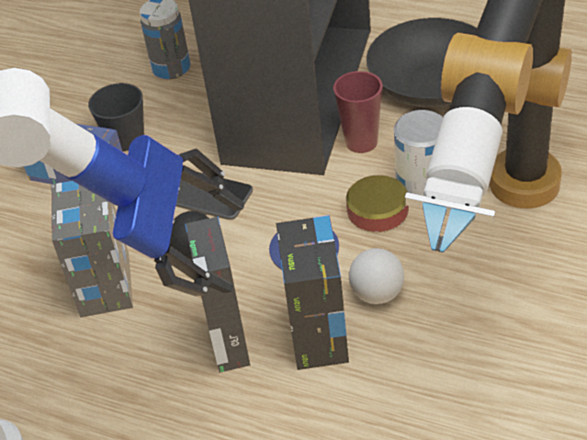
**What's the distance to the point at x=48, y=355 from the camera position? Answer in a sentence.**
The point at x=48, y=355 is at a depth of 54.9 inches.

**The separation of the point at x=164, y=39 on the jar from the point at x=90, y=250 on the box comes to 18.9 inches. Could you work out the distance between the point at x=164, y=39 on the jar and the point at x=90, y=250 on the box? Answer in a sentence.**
Measured in 3D, the distance from the point at x=164, y=39 on the jar to the point at x=90, y=250 on the box is 18.9 inches.

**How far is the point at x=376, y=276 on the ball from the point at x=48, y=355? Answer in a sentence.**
A straight line from the point at x=376, y=276 on the ball to the point at x=48, y=355 would be 16.9 inches long.

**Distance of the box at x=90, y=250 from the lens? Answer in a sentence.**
The z-distance from the camera to the box at x=90, y=250 is 53.1 inches.

